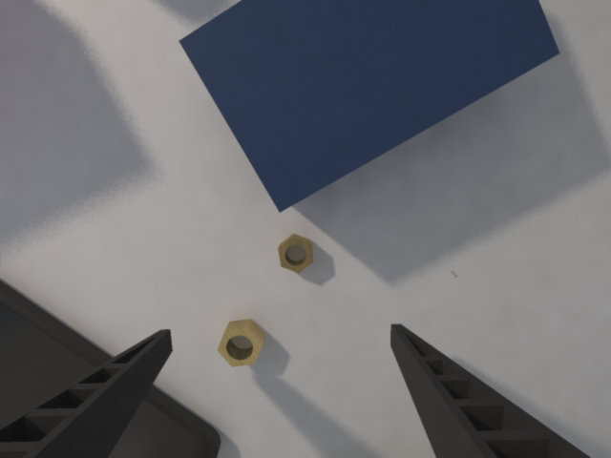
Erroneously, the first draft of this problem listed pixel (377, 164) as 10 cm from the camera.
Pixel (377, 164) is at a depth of 13 cm.
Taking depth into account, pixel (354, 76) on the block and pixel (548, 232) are 10 cm apart.
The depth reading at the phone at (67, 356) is 14 cm.
